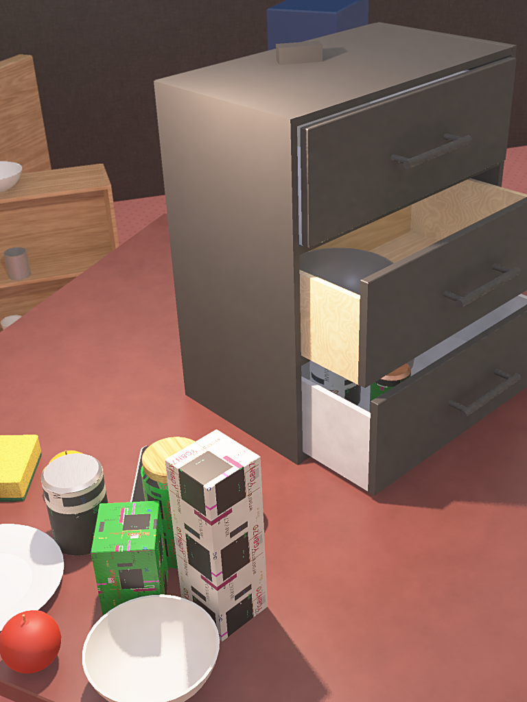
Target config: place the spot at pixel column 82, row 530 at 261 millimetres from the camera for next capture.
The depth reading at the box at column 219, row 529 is 914 millimetres.
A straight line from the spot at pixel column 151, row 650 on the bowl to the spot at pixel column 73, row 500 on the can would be 200 millimetres long.
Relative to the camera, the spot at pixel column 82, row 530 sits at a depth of 1089 millimetres.
